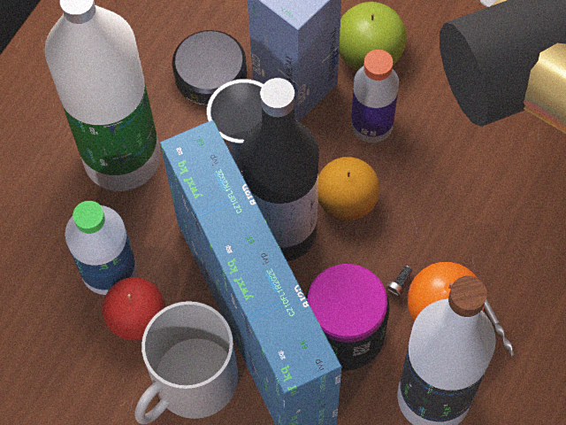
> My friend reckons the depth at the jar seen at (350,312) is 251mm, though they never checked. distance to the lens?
That's 1234mm.
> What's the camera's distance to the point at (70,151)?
The depth is 1426mm.
